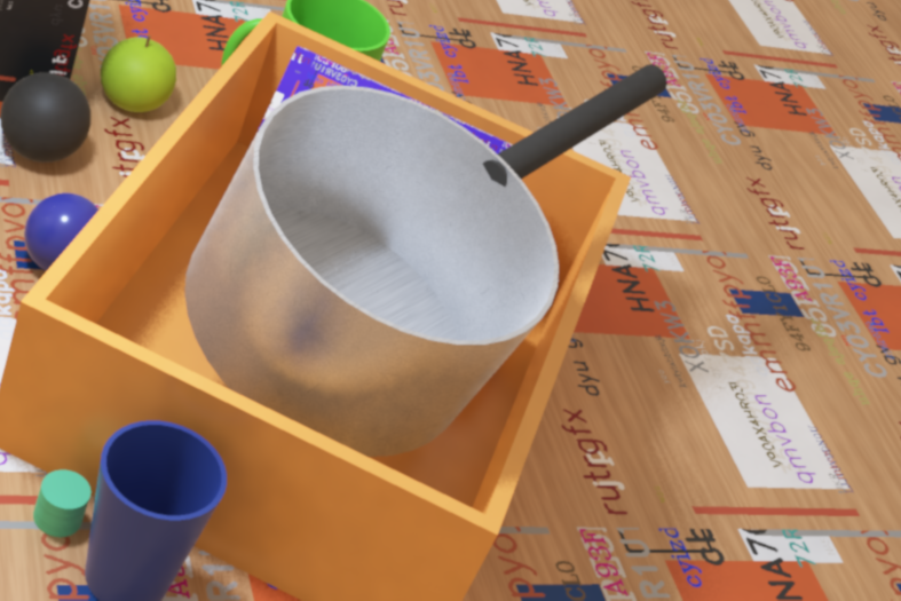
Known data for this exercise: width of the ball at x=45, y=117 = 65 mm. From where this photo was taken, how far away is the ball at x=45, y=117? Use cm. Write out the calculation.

True size = 6.5 cm (given)
Edges: (14, 85), (77, 148)
Size in pixels = sqrt((77 - 14)**2 + (148 - 85)**2) = 89 px
Focal length ~ 1710 px
Depth = focal length * true size / size in pixels = 1710 * 6.5 / 89 = 124.9 cm
